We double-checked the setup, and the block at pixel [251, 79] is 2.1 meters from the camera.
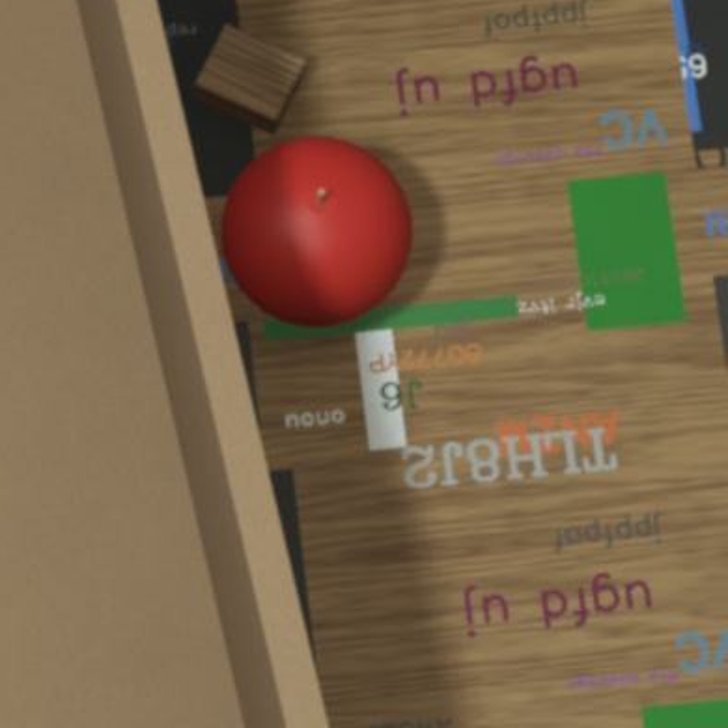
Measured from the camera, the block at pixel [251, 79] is 2.1 meters away.
